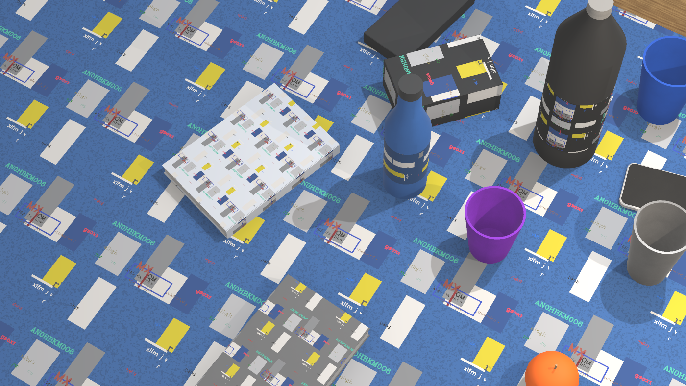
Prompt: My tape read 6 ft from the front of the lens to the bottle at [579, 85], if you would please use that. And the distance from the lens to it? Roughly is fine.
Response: 6 ft

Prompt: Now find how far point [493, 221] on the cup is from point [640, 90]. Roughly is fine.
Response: Approx. 1 ft

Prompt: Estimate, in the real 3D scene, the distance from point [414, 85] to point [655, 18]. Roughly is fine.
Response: Approx. 5 ft

